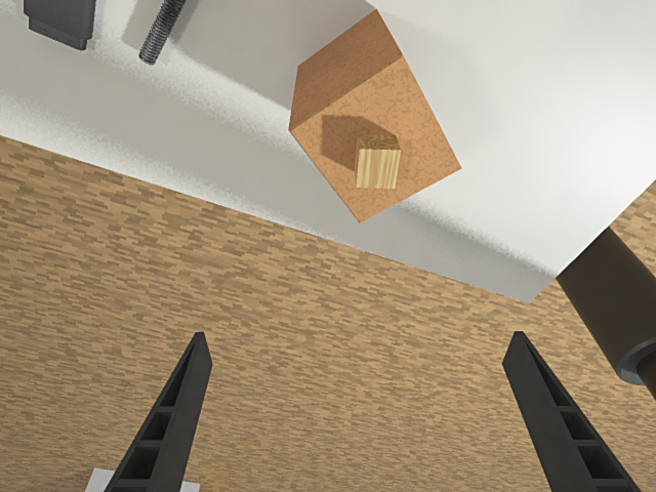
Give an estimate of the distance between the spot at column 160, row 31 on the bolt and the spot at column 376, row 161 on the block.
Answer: ~15.5 centimeters
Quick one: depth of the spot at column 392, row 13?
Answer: ~24.3 centimeters
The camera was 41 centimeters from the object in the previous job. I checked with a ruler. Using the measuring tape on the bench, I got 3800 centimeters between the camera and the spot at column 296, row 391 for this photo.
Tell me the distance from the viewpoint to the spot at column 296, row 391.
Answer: About 192.3 centimeters, going by the photo. Is 3800 centimeters a typo?
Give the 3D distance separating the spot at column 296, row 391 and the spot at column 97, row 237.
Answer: ~108.1 centimeters
